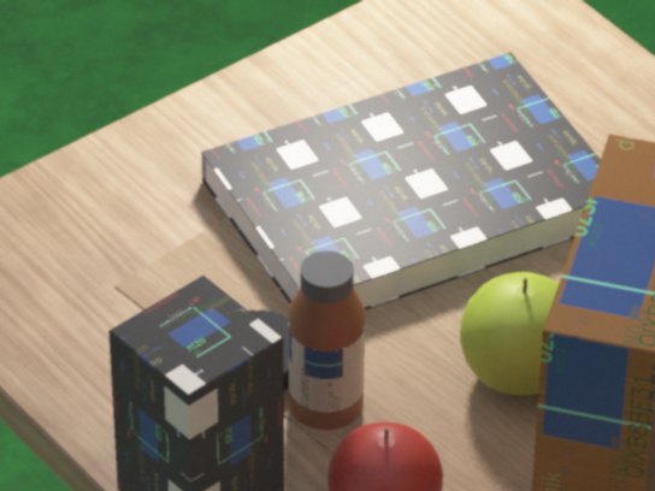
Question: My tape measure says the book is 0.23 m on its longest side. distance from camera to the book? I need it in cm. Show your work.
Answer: Real size ~ 23.0 cm (from the question)
Endpoints: (246, 242), (579, 135)
Size in pixels = sqrt((579 - 246)**2 + (242 - 135)**2) = 350 px
Focal length ~ 3490 px
Distance from the camera = focal length * real size / size in pixels = 3490 * 23.0 / 350 = 229.3 cm
